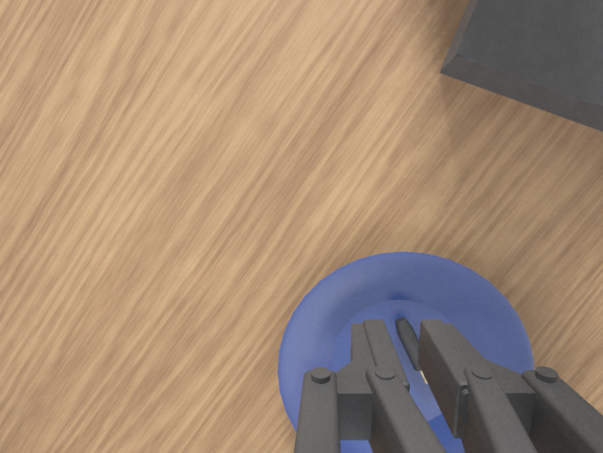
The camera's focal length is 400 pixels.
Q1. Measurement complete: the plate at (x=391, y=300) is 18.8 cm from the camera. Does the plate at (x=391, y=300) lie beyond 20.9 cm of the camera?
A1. no

